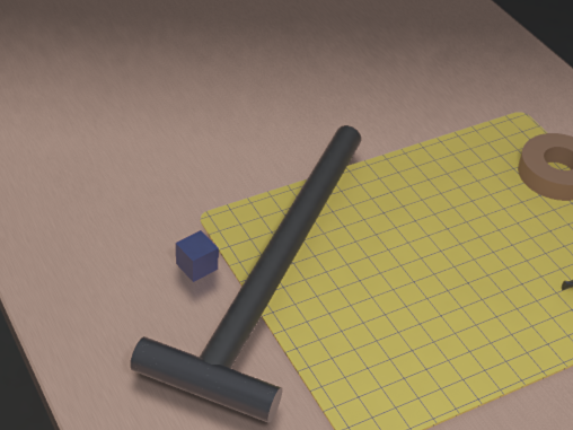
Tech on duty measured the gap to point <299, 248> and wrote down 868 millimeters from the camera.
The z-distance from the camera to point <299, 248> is 868 millimeters.
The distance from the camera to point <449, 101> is 1039 millimeters.
